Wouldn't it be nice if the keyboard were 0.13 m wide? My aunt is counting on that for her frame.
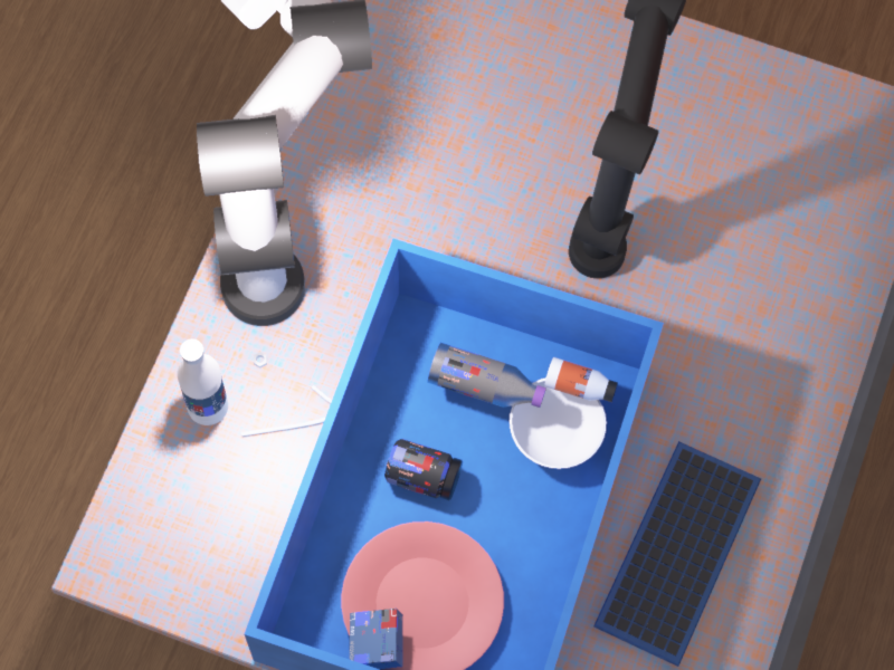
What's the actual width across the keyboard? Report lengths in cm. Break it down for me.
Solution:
Depth ~ 282.2 cm
Edges: (635, 534), (719, 572)
Size in pixels = sqrt((719 - 635)**2 + (572 - 534)**2) = 92 px
Focal length ~ 1990 px
True size = depth * size in pixels / focal length = 282.2 * 92 / 1990 = 13.0 cm
